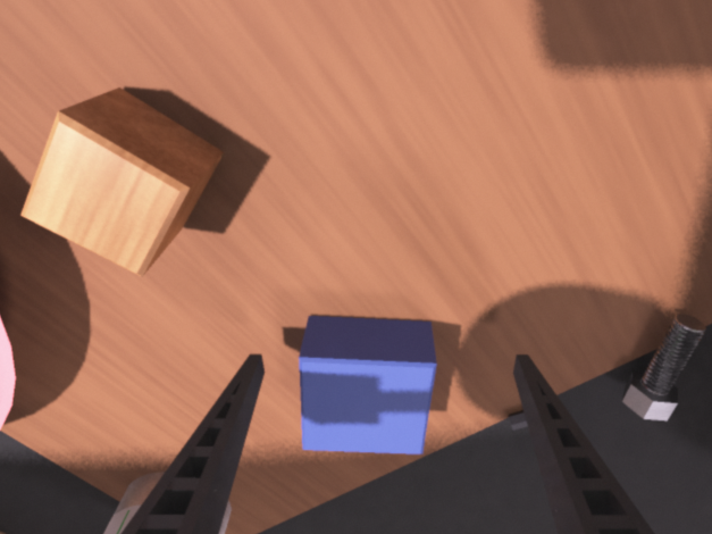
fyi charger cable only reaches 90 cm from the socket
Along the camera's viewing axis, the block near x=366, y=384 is 15.1 cm out.
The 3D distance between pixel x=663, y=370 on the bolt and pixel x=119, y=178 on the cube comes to 17.7 cm.
